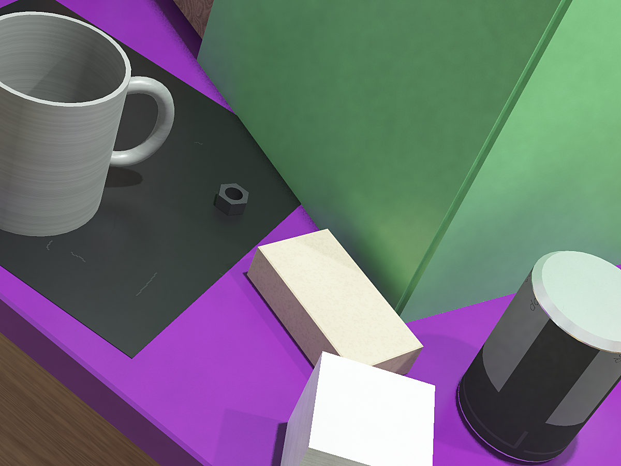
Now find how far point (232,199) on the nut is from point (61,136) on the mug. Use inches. Looks like 6.1 inches.
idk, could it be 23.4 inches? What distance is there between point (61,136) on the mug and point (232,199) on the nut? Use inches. It comes to 6.1 inches.
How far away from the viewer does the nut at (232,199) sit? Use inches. Estimated at 27.8 inches.
